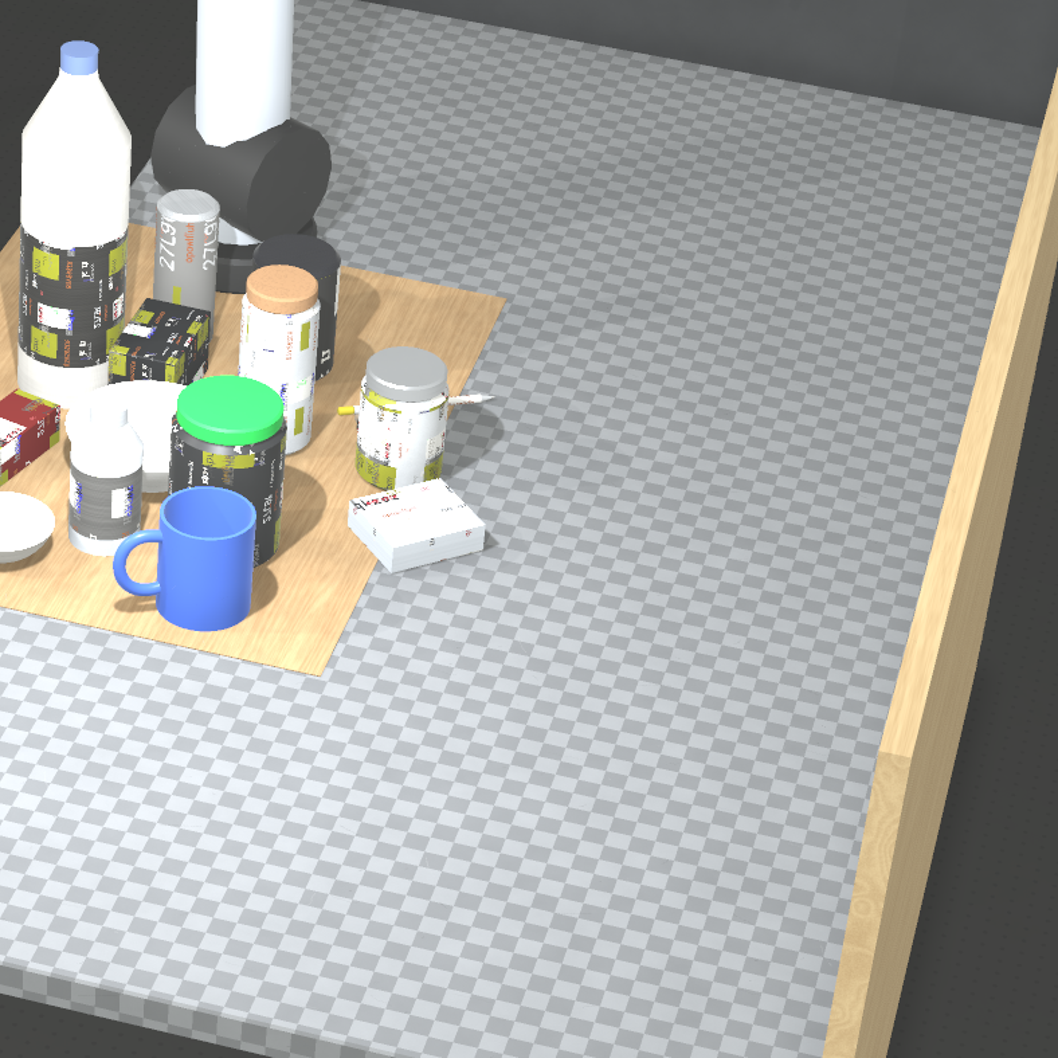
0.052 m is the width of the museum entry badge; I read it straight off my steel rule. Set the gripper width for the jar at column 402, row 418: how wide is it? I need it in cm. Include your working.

Depth ~ 299.0 cm
Edge pixels: (358, 415), (445, 423)
Size in pixels = sqrt((445 - 358)**2 + (423 - 415)**2) = 87 px
Focal length ~ 3710 px
Real size = depth * size in pixels / focal length = 299.0 * 87 / 3710 = 7.0 cm
